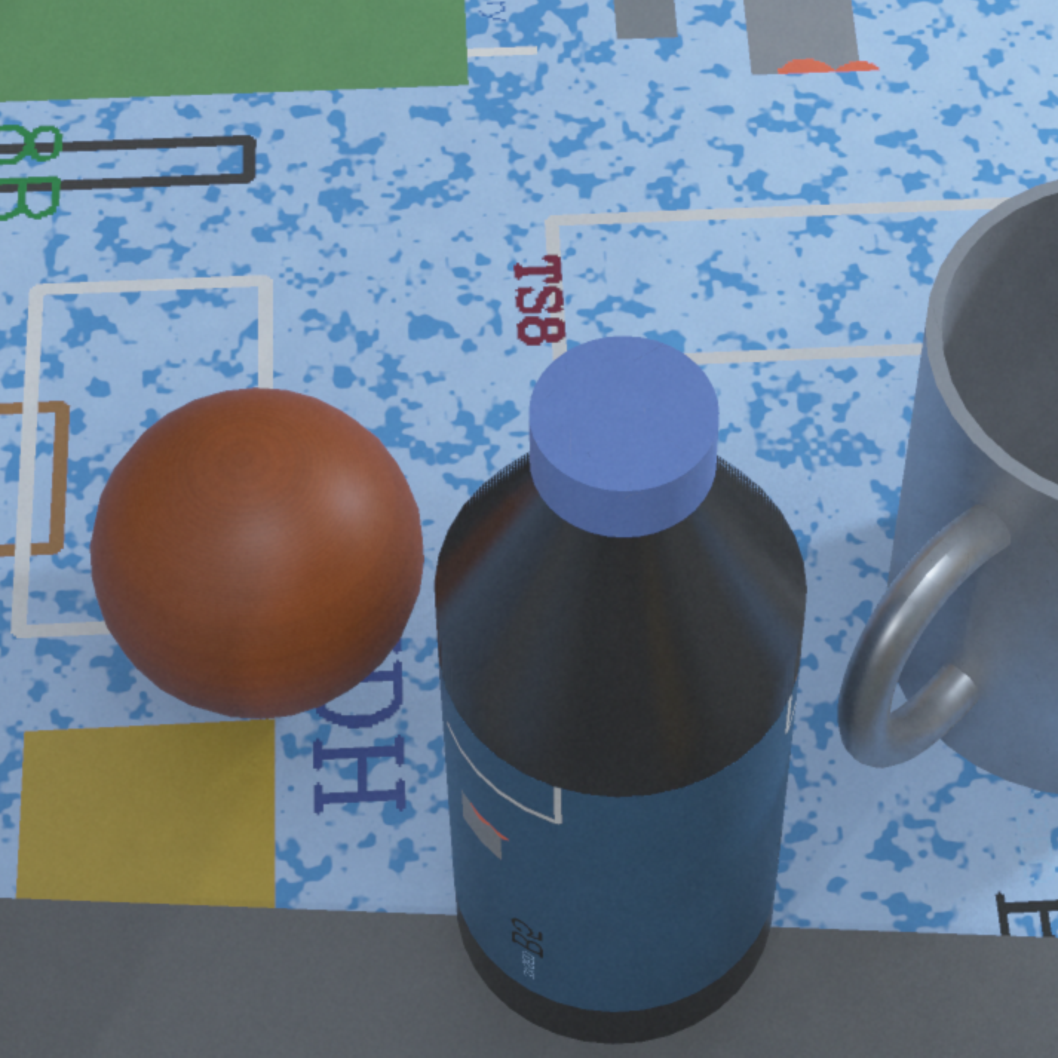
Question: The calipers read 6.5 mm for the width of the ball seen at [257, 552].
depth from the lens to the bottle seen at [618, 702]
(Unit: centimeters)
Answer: 52.6 centimeters.

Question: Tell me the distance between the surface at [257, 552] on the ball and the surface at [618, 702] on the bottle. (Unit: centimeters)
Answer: 11.7 centimeters.

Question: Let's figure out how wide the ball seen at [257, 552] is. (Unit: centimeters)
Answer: That 6.5 mm doesn't fit this picture. I'd estimate 6.5 centimeters.

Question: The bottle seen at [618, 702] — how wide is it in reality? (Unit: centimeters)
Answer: 6.2 centimeters.

